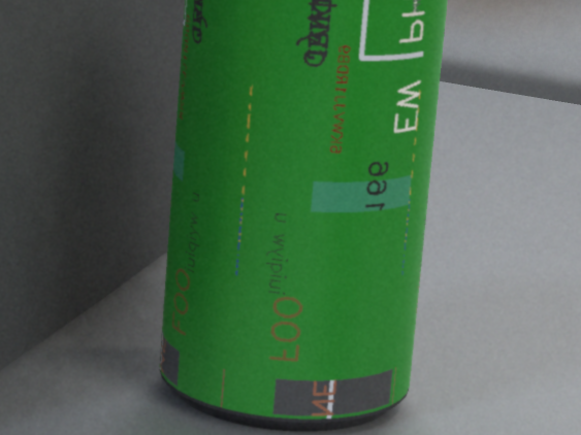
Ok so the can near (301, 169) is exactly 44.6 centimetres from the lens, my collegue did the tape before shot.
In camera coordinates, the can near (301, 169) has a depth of 44.6 centimetres.
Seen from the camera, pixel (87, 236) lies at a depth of 52.4 centimetres.
